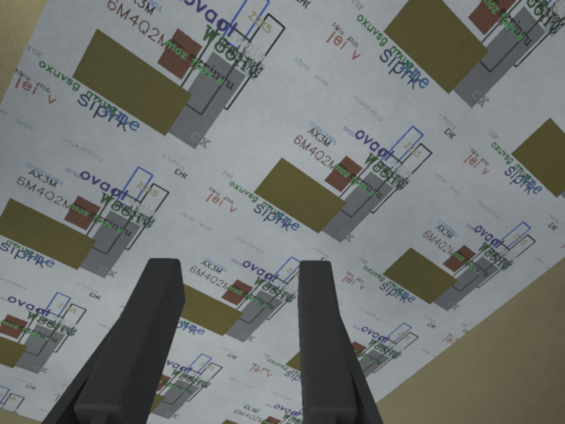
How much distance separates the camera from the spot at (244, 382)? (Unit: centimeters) About 19.7 centimetres from the camera.
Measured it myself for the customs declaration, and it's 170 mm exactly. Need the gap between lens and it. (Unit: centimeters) The stated value is 17 centimetres.
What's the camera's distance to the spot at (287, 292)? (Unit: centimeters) That's 14.7 centimetres.
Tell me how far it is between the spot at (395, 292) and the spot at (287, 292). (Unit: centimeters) 4.2 centimetres
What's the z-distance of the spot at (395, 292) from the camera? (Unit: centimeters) It's 15.1 centimetres away.
